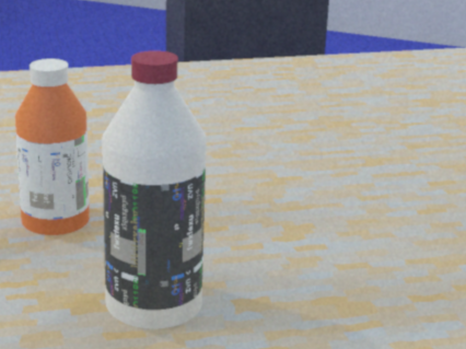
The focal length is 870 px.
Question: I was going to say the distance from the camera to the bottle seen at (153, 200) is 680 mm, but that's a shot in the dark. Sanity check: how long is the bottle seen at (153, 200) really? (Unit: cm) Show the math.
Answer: Depth ≈ 57.7 cm
Edge pixels: (154, 50), (154, 327)
Size in the image = 327 - 50 = 277 px
Actual size = depth * size in the image / focal length = 57.7 * 277 / 870 = 18.4 cm
